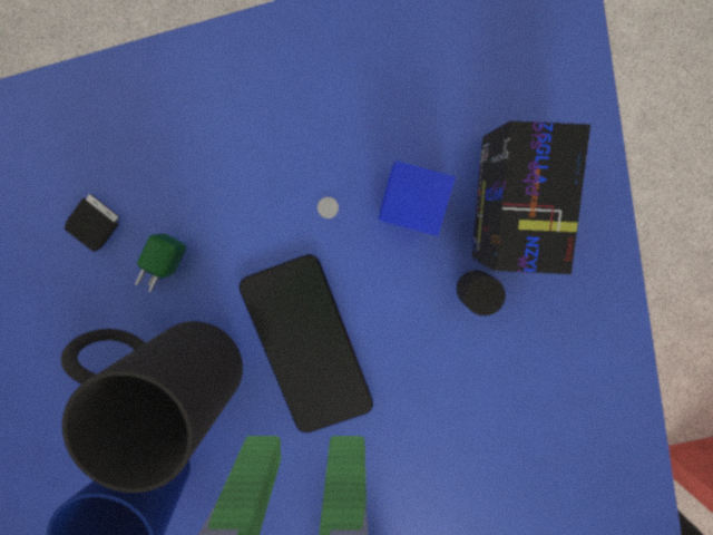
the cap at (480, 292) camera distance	332 millimeters.
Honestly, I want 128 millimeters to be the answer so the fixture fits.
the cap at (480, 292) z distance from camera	332 millimeters.
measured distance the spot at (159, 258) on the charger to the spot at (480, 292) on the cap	269 millimeters.
